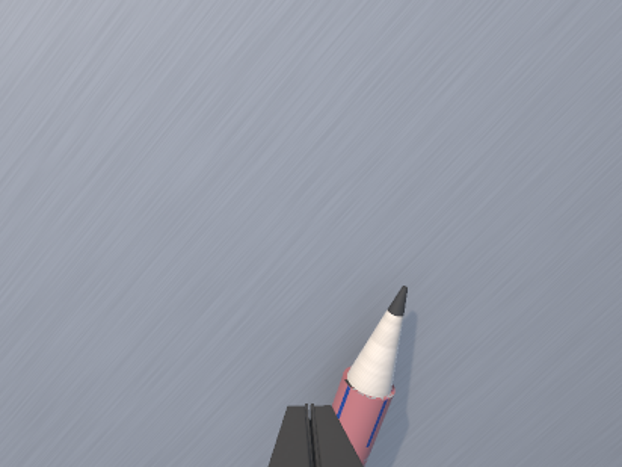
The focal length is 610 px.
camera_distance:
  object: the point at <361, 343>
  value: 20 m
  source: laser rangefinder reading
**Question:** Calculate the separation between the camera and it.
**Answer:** I think there's been a mix-up: it looks like 19.9 cm, not 20 m.

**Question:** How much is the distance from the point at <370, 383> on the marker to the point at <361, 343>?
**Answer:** 1.5 cm.

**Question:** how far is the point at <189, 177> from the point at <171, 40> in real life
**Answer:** 3.5 cm.

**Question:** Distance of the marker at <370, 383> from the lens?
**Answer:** 18.8 cm.

